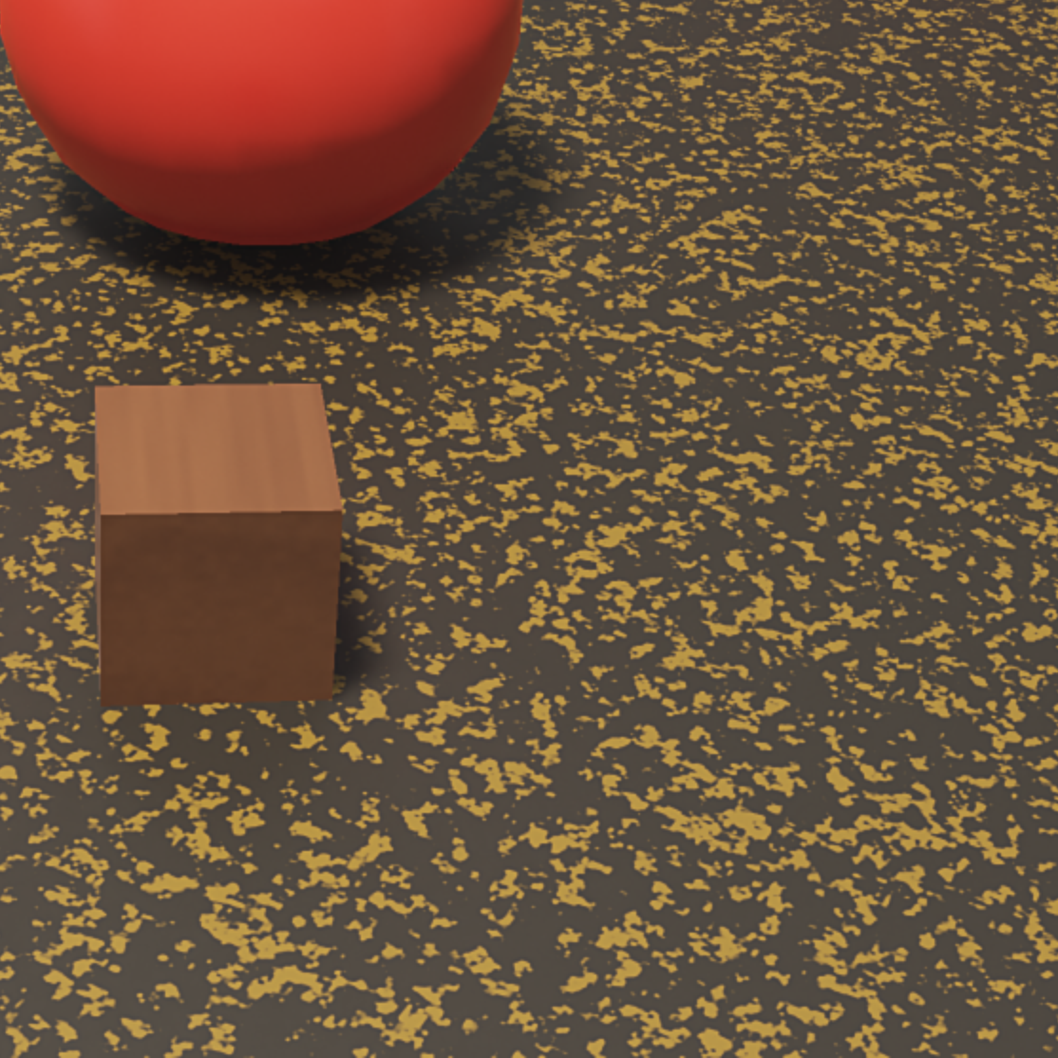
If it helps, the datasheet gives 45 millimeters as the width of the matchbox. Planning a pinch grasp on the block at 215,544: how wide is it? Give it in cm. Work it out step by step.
Distance ~ 33.3 cm
Edges: (95, 546), (340, 542)
Size in pixels = sqrt((340 - 95)**2 + (546 - 542)**2) = 245 px
Focal length ~ 2730 px
Physical size = distance * size in pixels / focal length = 33.3 * 245 / 2730 = 3.0 cm
